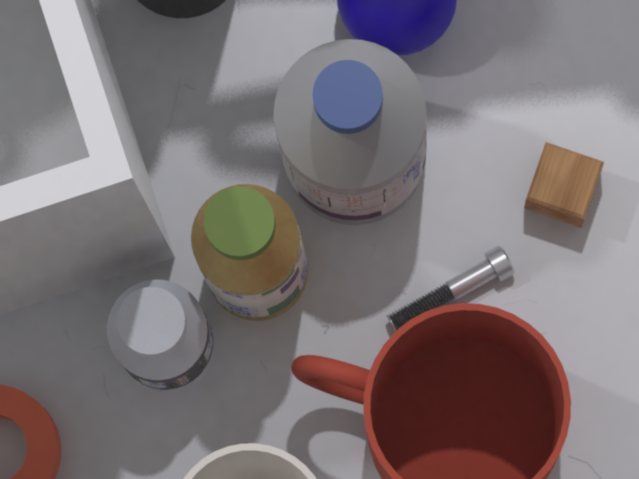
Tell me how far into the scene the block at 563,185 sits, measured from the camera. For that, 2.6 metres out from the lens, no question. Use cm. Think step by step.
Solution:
Distance = 260.0 cm (from the question)
There's nothing to calculate: the depth is 260.0 cm.
